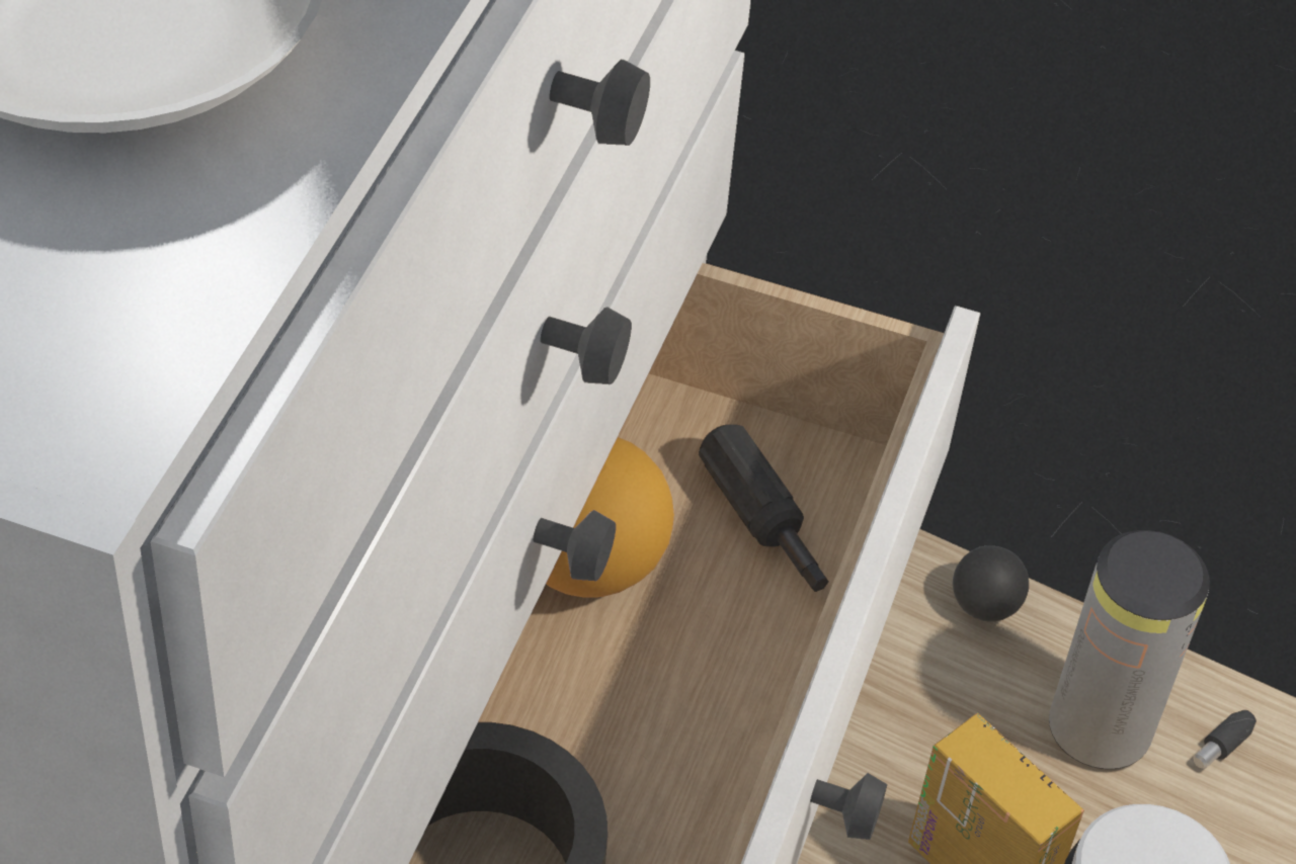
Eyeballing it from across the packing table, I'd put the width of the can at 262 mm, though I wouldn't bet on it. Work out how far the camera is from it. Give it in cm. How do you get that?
Real size ~ 5.2 cm
Edges: (1074, 632), (1180, 667)
Size in pixels = sqrt((1180 - 1074)**2 + (667 - 632)**2) = 112 px
Focal length ~ 2470 px
Distance = focal length * real size / size in pixels = 2470 * 5.2 / 112 = 114.7 cm
